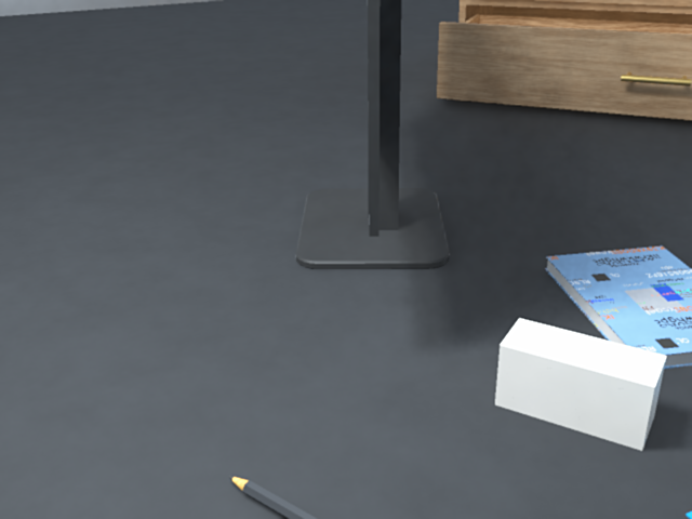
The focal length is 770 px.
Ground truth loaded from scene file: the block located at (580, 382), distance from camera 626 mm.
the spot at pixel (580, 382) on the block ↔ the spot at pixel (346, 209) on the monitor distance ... 500 mm
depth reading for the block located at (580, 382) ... 626 mm
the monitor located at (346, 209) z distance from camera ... 1057 mm
